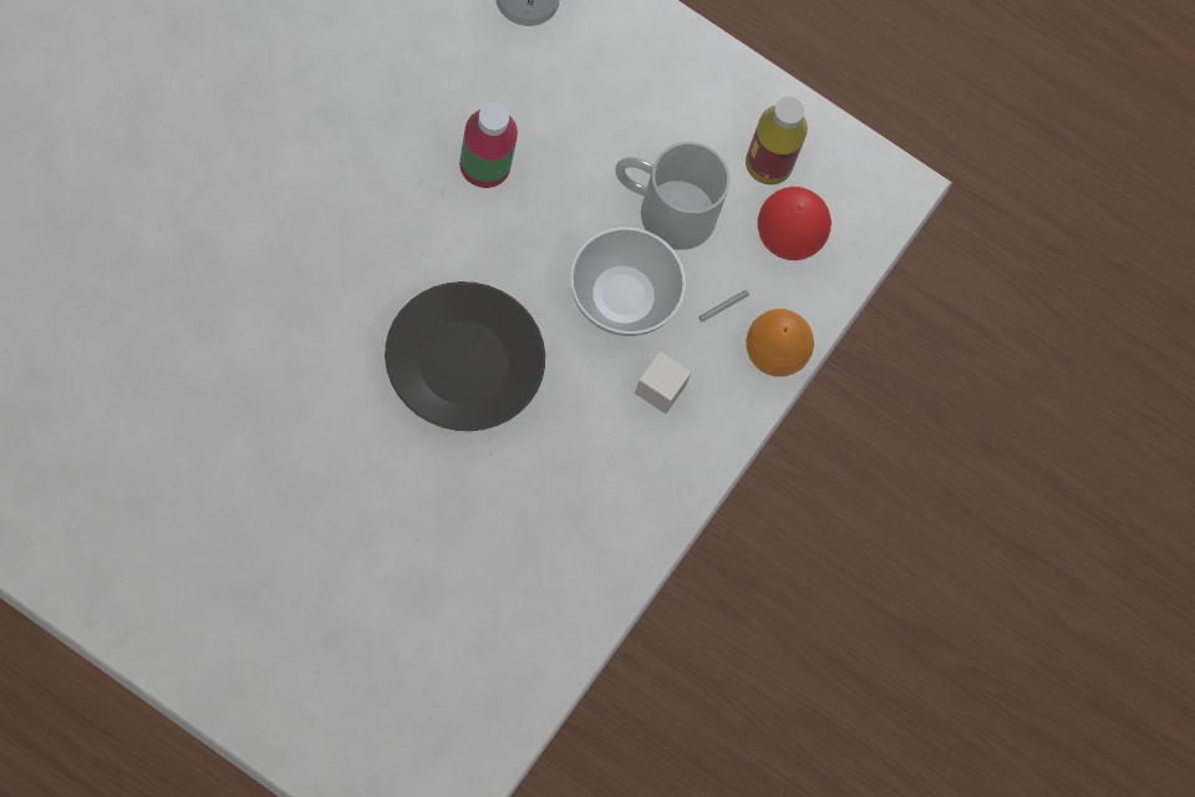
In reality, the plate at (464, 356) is 16 centimeters wide.
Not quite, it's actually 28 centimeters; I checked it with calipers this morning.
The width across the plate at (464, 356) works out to 28 centimeters.
